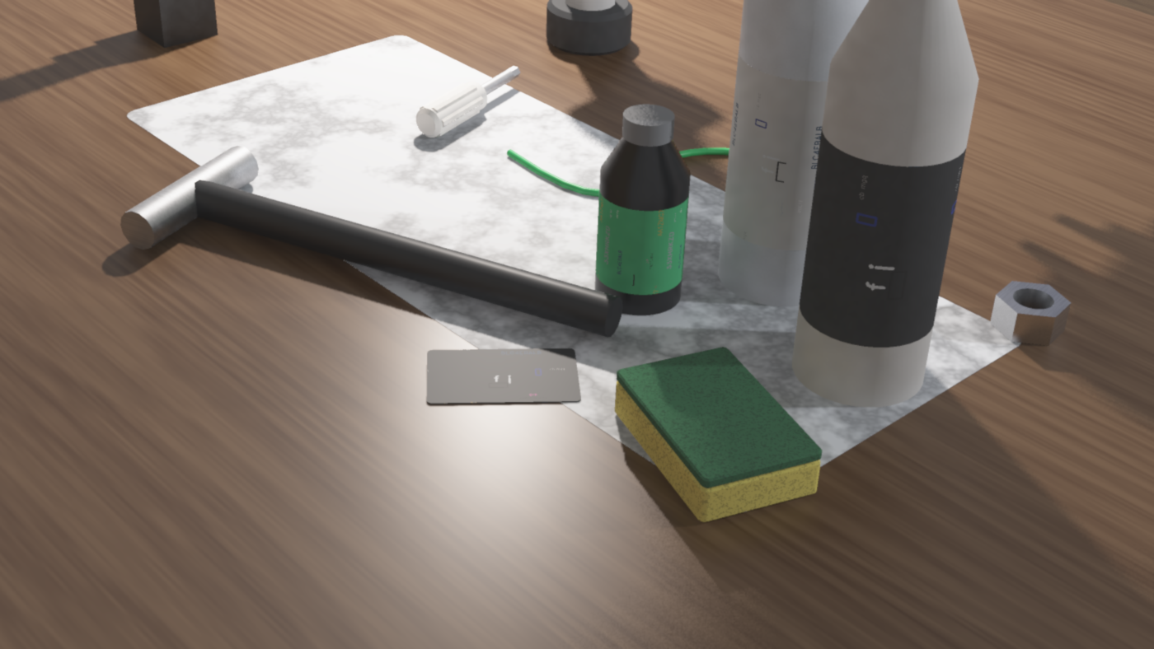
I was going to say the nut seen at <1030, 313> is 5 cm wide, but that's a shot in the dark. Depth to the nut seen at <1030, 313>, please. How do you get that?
Real size ≈ 4.3 cm
Edge pixels: (994, 306), (1066, 320)
Size in pixels = √((1066 − 994)² + (320 − 306)²) = 73 px
Focal length ≈ 1560 px
Depth = focal length × real size ÷ size in pixels = 1560 × 4.3 ÷ 73 = 91.9 cm
